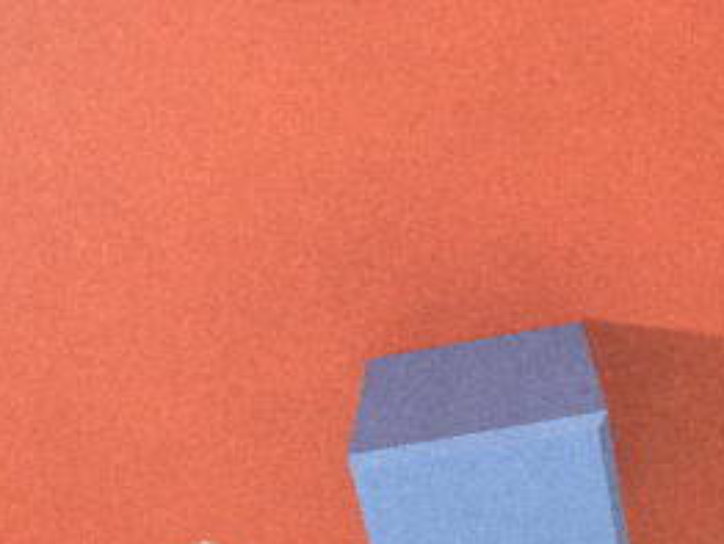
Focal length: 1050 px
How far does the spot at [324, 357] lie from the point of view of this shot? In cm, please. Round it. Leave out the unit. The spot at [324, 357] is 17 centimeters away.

17

